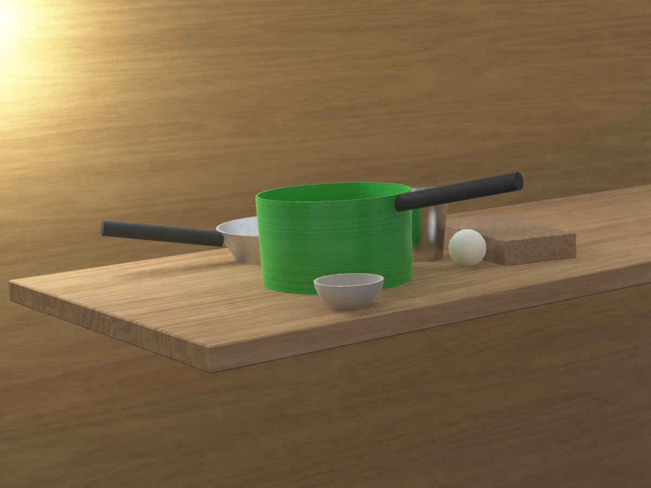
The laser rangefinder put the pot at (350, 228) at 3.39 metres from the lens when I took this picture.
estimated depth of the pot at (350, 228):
3.39 metres
